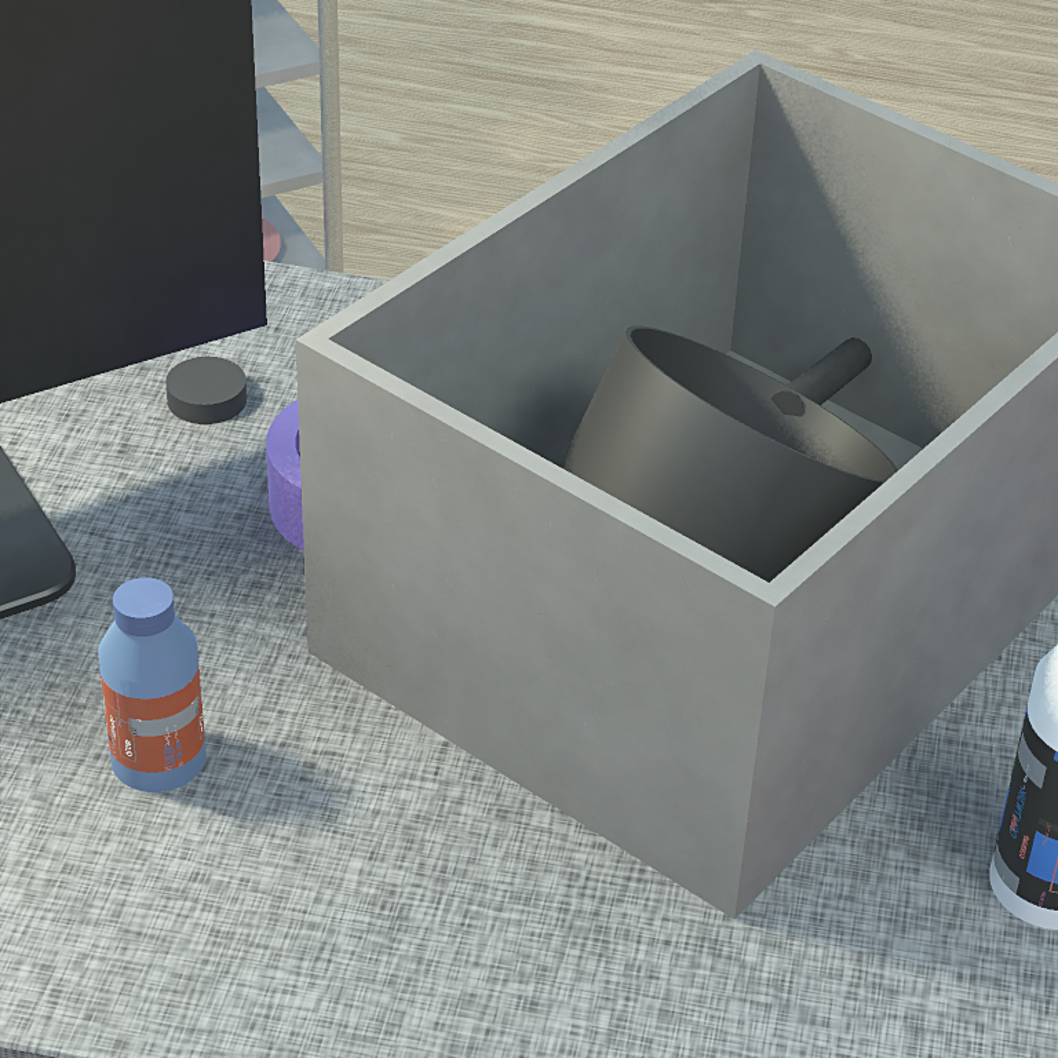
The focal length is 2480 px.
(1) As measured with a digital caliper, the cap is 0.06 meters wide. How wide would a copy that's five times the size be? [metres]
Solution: 0.3 meters
